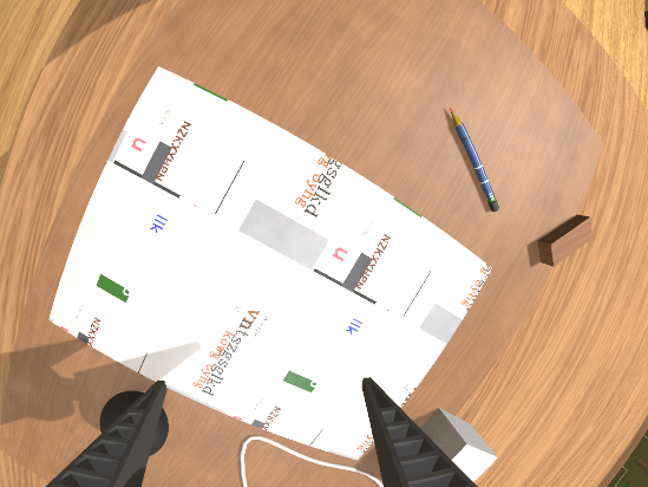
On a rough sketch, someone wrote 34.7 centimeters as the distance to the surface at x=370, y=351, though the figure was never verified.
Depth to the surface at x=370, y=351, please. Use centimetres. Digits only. 26
